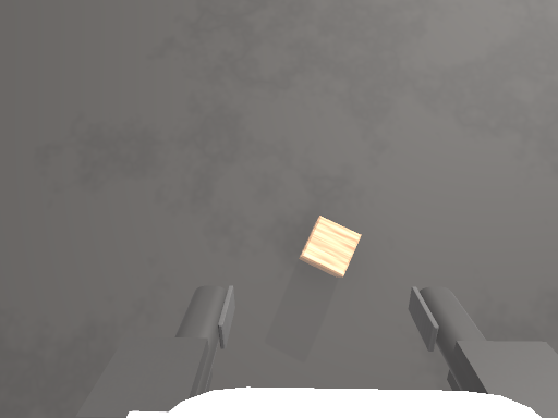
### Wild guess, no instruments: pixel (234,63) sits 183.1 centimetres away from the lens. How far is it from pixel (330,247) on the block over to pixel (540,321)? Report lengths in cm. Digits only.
14.2

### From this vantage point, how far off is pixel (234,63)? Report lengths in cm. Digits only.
24.6

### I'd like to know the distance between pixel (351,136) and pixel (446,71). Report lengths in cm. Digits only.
8.7

